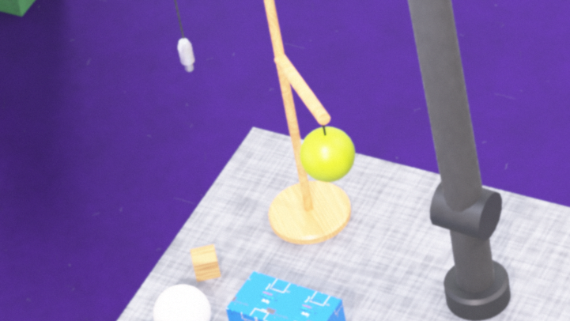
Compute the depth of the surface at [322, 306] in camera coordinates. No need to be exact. approx. 3.3 metres
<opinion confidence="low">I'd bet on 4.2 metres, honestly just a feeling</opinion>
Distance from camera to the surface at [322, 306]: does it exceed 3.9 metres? no
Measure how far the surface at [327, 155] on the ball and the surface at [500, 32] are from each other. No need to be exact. approx. 1.6 metres
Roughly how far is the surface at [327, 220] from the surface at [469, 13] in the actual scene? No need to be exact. approx. 1.4 metres
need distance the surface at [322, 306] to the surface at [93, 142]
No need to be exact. approx. 1.5 metres
